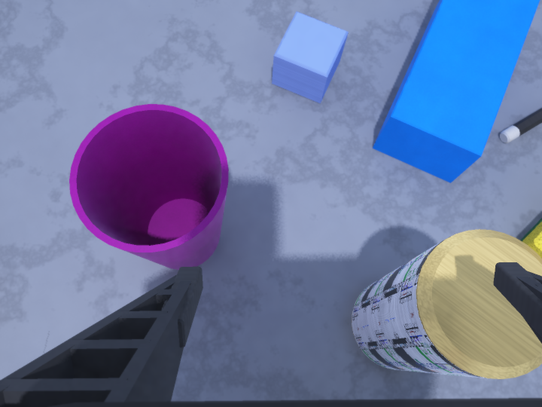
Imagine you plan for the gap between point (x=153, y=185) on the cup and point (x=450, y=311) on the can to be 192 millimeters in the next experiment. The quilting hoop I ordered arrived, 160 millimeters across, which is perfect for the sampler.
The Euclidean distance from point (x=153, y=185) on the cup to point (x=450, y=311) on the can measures 181 millimeters.
